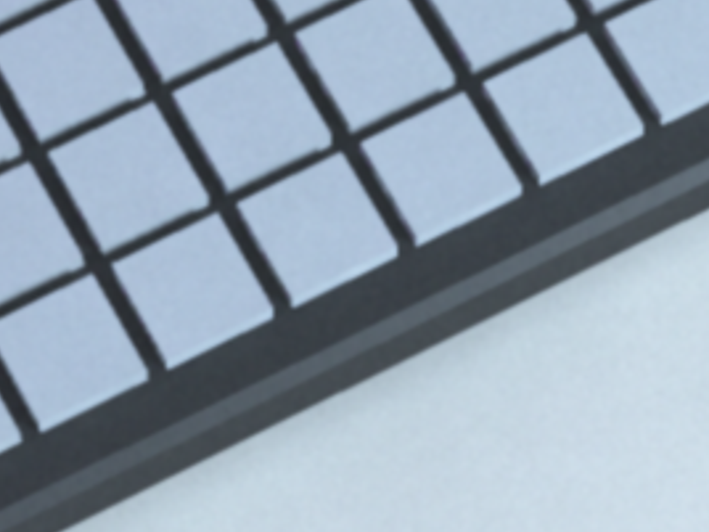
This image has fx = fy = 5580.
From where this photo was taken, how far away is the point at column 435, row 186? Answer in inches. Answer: 29.8
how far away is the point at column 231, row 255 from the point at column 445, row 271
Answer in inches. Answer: 1.1
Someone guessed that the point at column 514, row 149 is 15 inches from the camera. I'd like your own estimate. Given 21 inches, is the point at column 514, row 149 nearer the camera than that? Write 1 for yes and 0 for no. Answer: 0
